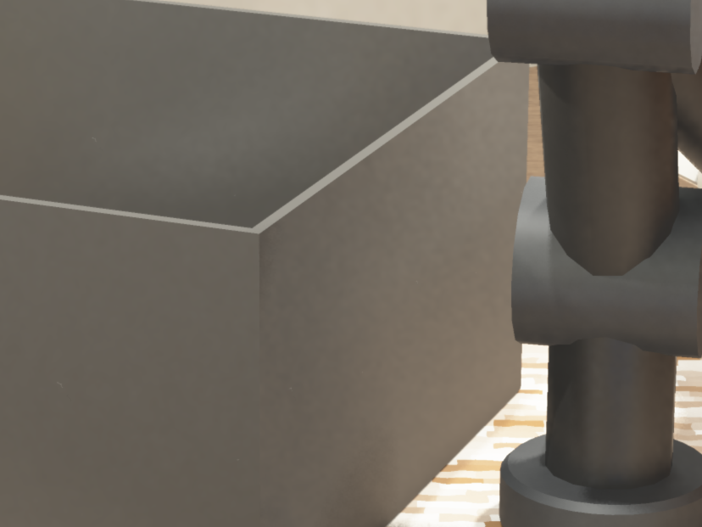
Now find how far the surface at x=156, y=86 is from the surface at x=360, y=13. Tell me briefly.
Estimated: 391 cm.
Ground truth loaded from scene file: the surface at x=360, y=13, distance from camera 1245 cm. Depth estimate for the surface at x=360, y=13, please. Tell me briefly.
I'll go with the given 1245 cm.
